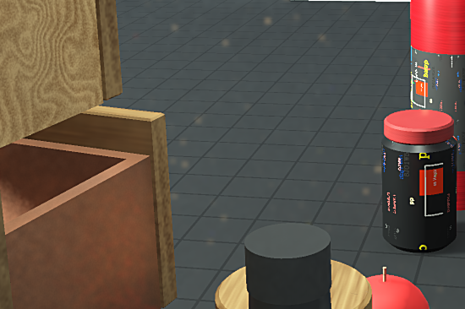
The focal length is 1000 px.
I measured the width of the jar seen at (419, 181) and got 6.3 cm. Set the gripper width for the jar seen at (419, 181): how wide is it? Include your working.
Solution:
True size = 6.3 cm (from the question)
So the width is 6.3 cm.
